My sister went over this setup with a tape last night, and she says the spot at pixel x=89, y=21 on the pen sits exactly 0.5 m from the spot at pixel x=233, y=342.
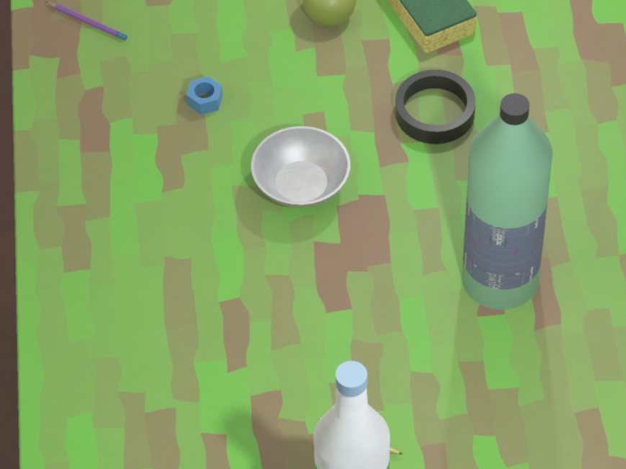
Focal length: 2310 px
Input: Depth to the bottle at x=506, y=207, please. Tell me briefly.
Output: The depth is 2.4 m.
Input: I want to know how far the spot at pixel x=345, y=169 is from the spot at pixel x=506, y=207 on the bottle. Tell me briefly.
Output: It comes to 0.3 m.
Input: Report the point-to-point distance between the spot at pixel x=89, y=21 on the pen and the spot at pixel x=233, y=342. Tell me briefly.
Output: Using the given value, 0.5 m.
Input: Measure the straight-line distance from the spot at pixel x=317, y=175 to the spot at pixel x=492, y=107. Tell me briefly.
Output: Straight line: 0.2 m.
